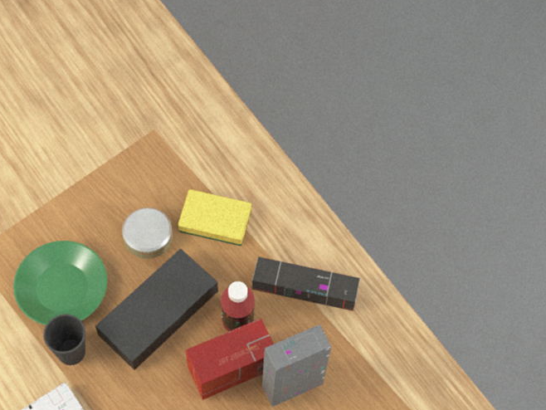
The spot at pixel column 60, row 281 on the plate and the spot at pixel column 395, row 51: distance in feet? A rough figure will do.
~4 feet
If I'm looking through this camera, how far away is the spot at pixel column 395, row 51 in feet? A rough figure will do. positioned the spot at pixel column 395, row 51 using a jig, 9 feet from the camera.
That's given as 9 feet.
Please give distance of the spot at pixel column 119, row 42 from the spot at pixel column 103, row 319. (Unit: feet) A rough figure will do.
Straight line: 2 feet.
